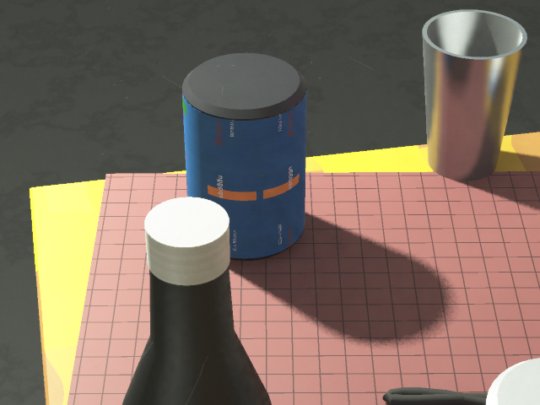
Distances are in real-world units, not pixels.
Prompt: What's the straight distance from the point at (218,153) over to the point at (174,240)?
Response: 320 mm

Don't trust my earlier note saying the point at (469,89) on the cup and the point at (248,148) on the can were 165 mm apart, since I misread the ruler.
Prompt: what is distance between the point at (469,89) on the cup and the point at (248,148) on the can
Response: It comes to 162 mm.

